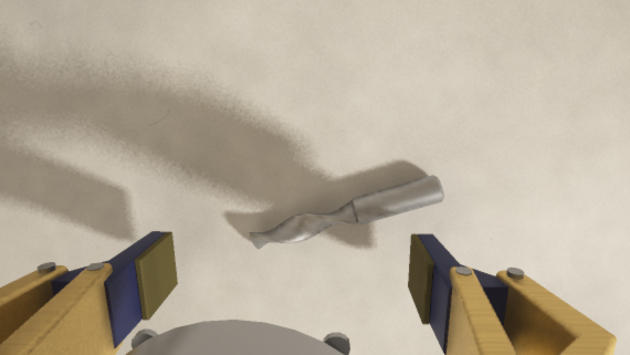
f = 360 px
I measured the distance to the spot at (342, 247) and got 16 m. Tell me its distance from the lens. About 16.1 cm, going by the photo. Is 16 m a typo?
